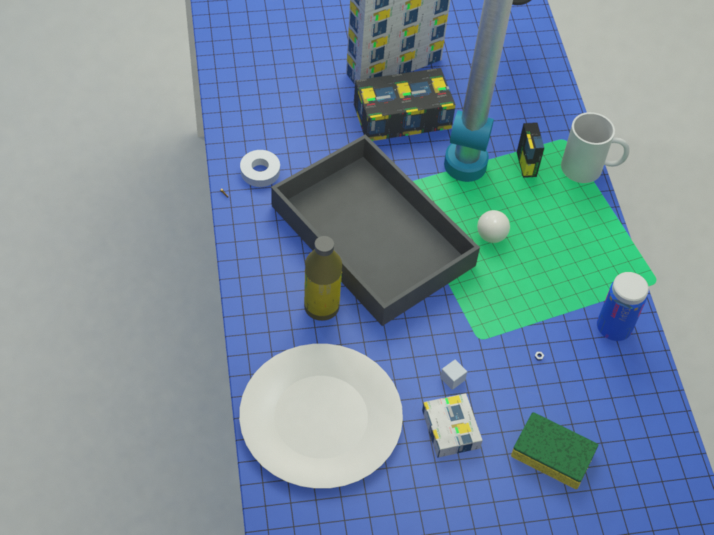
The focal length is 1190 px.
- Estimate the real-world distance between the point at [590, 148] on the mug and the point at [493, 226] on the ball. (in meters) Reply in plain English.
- About 0.23 m, straight-line.
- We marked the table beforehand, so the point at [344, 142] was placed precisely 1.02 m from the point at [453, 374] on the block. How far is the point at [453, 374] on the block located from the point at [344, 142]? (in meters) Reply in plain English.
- Straight line: 1.02 m.
